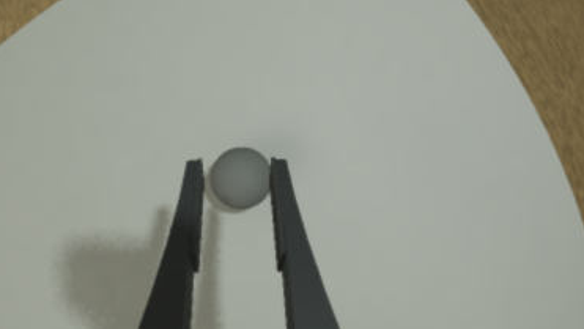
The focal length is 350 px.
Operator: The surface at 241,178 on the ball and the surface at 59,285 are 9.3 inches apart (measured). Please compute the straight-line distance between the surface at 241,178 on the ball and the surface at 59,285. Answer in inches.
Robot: 9.3 inches.
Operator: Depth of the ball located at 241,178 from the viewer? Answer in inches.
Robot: ~10.9 inches.
